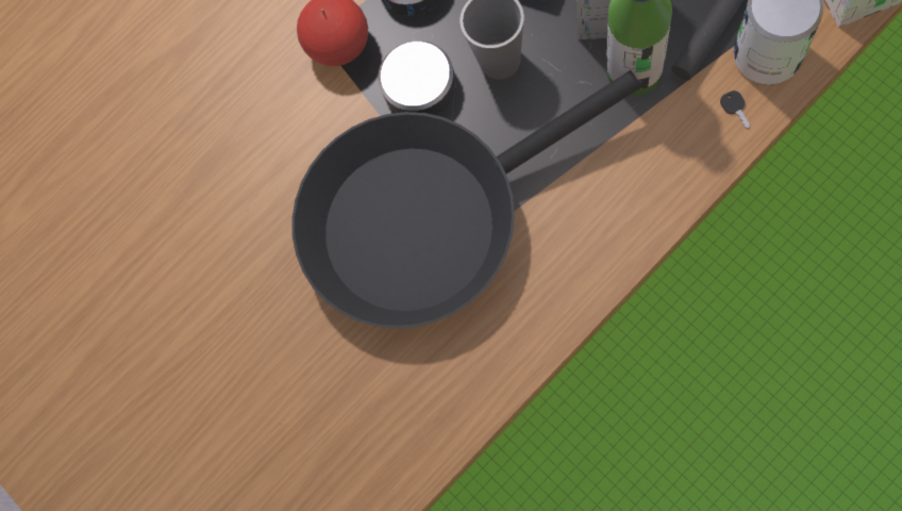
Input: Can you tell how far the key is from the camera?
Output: around 111.8 cm
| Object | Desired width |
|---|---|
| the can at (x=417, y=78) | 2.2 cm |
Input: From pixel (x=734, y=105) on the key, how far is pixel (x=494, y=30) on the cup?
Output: around 27.7 cm
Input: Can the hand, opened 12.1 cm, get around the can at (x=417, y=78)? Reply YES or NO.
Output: YES
